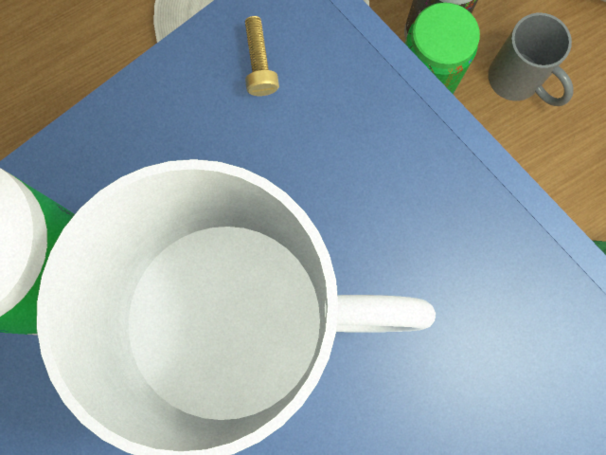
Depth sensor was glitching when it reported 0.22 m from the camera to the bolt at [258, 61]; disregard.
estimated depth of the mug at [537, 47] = 0.76 m.
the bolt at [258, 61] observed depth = 0.29 m.
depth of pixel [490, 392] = 0.27 m.
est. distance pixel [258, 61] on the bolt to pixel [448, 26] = 0.41 m.
